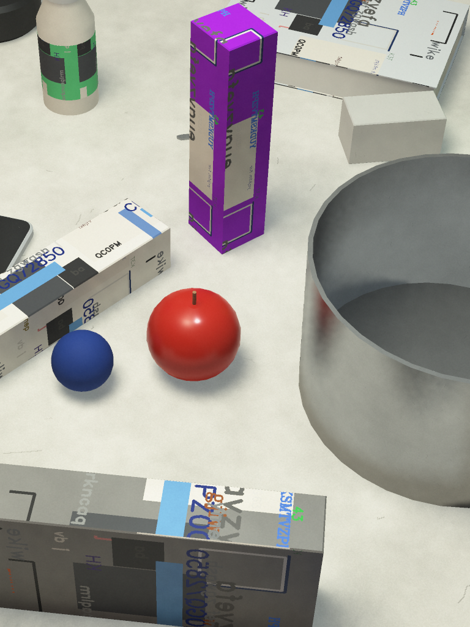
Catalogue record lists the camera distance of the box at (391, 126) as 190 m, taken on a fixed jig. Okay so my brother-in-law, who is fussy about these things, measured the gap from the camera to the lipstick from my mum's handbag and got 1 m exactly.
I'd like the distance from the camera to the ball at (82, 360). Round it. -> 0.76 m.
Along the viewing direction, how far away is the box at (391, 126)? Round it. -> Roughly 0.94 m. The 190 m figure must have the wrong number or unit.
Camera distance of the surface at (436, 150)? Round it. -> 0.97 m.
